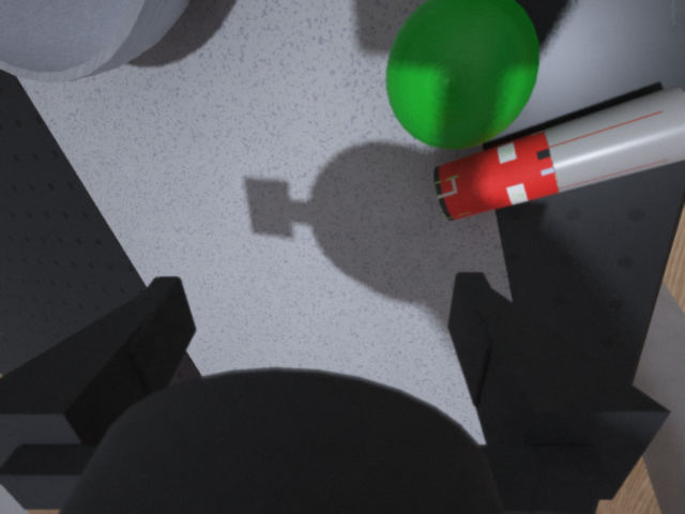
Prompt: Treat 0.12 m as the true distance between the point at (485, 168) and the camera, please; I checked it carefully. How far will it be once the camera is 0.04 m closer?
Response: 0.08 m

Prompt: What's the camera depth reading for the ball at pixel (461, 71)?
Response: 0.09 m

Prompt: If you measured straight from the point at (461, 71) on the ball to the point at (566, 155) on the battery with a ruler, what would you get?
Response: 0.04 m

